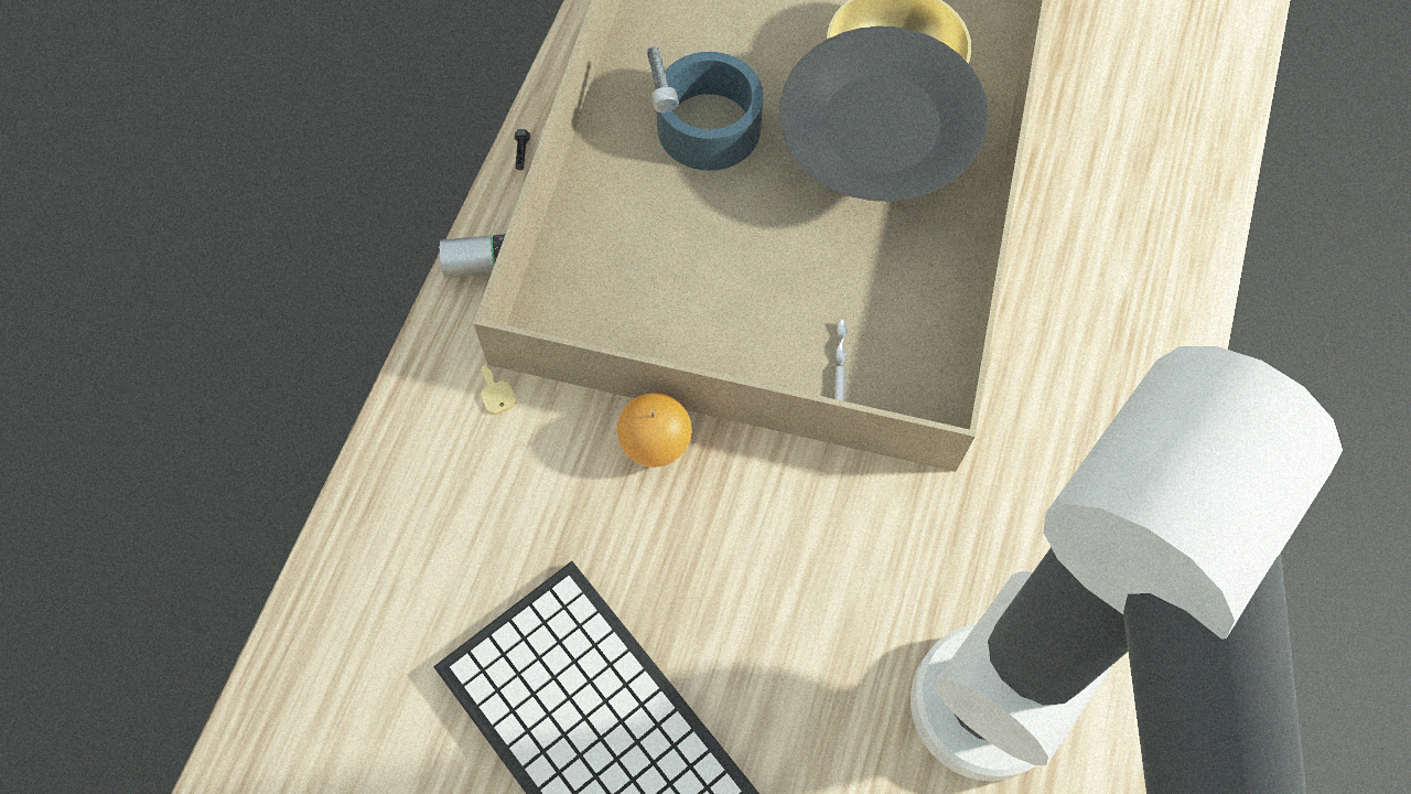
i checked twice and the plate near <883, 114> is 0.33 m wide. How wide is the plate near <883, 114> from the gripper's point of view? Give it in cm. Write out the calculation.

True size ≈ 33.0 cm (as stated)
So the width is 33.0 cm.
